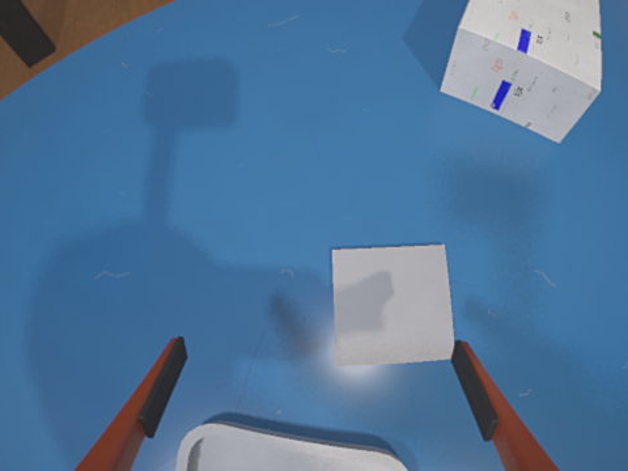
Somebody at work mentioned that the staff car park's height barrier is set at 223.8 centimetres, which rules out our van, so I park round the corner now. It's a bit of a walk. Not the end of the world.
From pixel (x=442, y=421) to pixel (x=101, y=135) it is 29.5 centimetres.
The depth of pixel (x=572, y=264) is 19.6 centimetres.
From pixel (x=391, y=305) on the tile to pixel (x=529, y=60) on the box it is 15.8 centimetres.
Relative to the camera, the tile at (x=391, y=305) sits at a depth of 19.6 centimetres.
